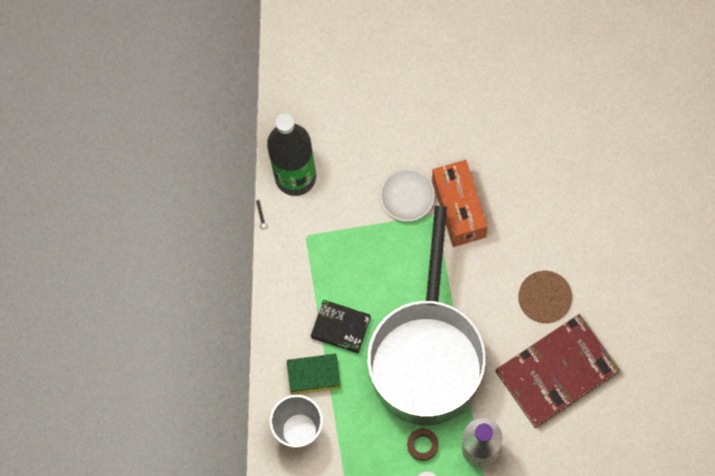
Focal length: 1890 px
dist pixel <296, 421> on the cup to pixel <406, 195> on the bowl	46 centimeters
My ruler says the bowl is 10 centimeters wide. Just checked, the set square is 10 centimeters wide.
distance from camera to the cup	348 centimeters
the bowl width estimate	10 centimeters
